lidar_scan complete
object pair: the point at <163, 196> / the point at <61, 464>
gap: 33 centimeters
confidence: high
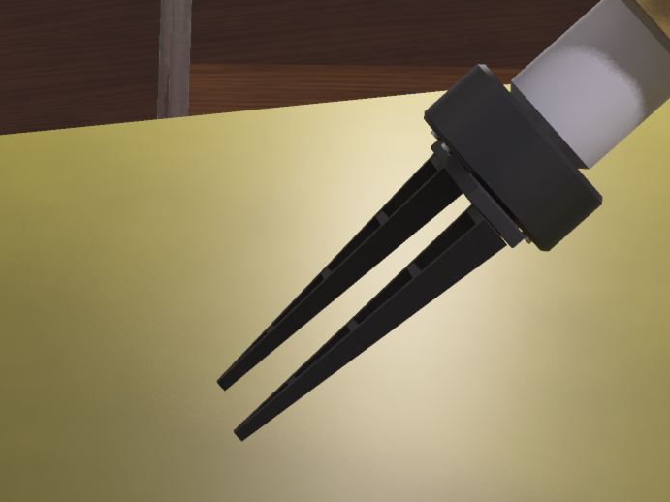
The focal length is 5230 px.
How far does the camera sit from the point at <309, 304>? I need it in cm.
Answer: 228 centimeters
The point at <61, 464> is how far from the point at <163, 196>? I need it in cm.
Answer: 33 centimeters
